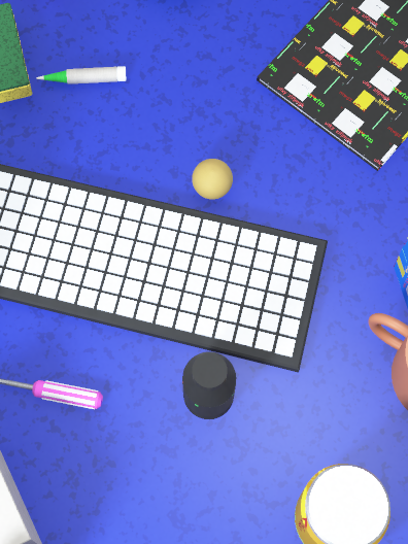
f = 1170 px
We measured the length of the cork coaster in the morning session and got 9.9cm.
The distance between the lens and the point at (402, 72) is 118.9cm.
